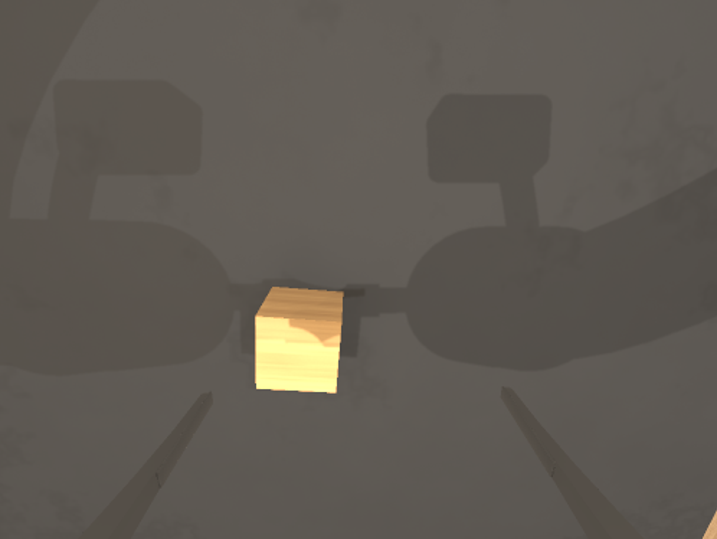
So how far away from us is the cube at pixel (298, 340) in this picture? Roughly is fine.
0.18 m.
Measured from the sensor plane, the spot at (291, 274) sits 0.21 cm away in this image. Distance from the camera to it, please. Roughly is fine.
That 0.21 cm doesn't fit this picture. I'd estimate 0.21 m.
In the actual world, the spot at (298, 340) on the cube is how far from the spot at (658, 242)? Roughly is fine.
0.22 m.
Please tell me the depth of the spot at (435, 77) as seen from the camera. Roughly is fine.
0.18 m.
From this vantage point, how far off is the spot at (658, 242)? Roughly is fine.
0.21 m.
